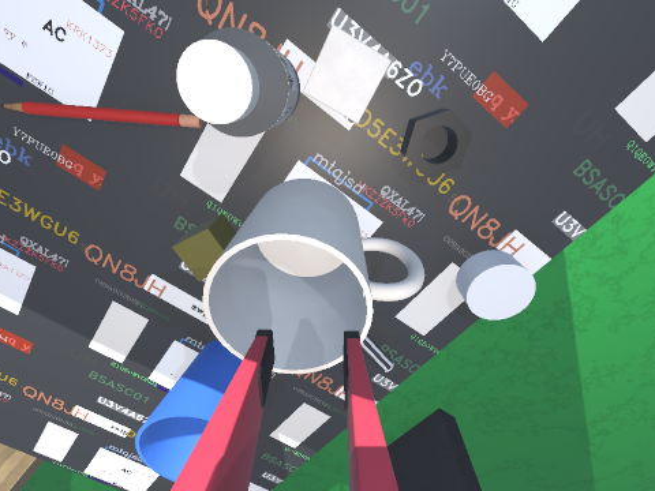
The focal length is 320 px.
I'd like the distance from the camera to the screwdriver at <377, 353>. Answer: 29.8 centimeters
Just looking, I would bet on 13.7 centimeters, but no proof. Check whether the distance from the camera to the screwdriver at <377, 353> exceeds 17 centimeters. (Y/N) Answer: Y
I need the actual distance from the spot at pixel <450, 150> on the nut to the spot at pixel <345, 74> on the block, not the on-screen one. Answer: 9 centimeters
